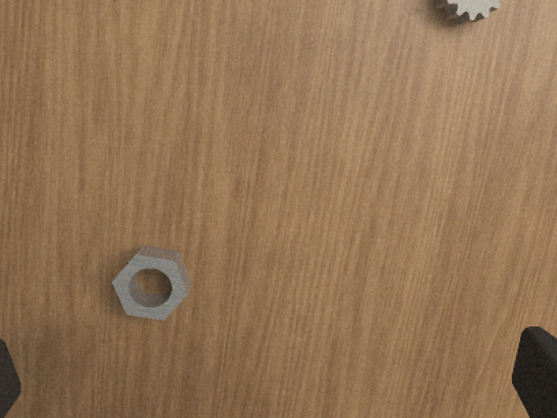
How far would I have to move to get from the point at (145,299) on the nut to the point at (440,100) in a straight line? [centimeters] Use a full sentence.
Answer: In the real scene, the point at (145,299) on the nut and the point at (440,100) are separated by 14.7 cm, point to point.
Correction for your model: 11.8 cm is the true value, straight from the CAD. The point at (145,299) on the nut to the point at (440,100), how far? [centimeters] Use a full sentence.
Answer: As the crow flies, the point at (145,299) on the nut to the point at (440,100) is 11.8 cm.
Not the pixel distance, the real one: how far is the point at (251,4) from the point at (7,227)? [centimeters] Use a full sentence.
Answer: The Euclidean distance from the point at (251,4) to the point at (7,227) measures 10.4 cm.
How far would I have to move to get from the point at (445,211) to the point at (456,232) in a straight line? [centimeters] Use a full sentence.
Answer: From the point at (445,211) to the point at (456,232) it is 0.9 cm.
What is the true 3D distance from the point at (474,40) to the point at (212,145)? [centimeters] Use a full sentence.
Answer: The direct distance between the point at (474,40) and the point at (212,145) works out to 9.2 cm.
